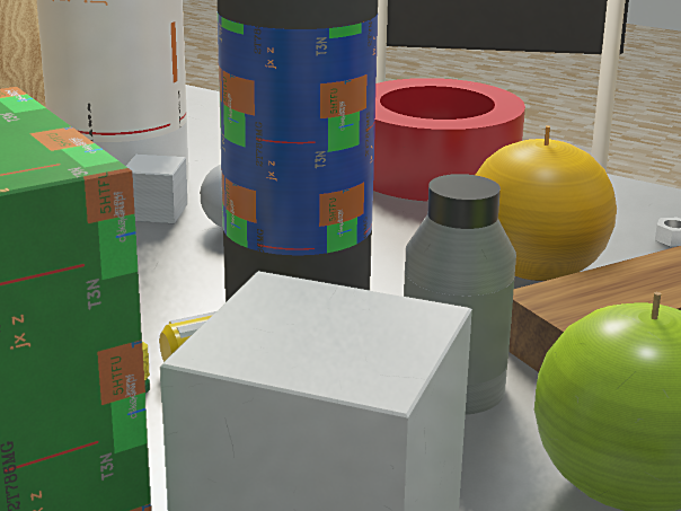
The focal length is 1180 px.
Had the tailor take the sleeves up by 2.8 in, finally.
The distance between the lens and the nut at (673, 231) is 26.7 in.
